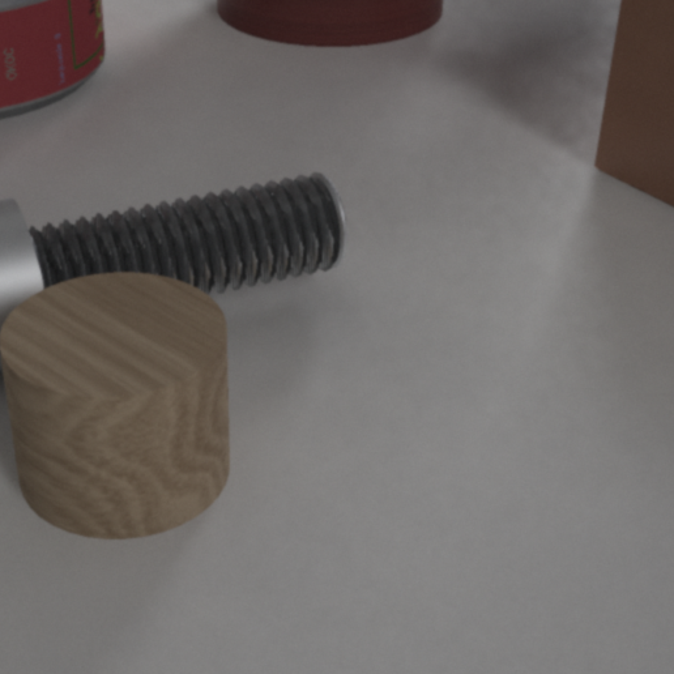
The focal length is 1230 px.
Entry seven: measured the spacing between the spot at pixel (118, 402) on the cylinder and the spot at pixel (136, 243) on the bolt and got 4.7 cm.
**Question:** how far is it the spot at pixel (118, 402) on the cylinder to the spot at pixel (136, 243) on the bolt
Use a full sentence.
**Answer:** Measured point to point, the spot at pixel (118, 402) on the cylinder and the spot at pixel (136, 243) on the bolt are 4.7 cm apart.

